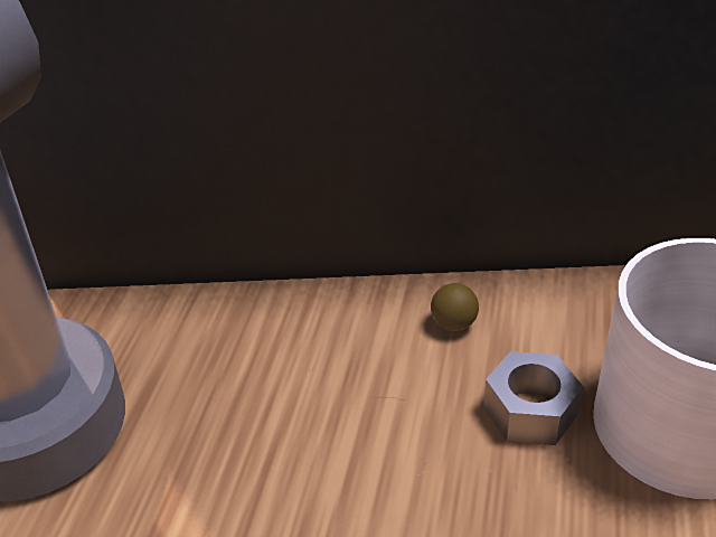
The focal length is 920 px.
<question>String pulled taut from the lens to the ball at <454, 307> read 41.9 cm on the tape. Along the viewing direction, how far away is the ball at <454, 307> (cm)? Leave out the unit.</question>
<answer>41.9</answer>
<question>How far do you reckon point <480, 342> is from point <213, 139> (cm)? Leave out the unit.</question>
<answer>15.4</answer>
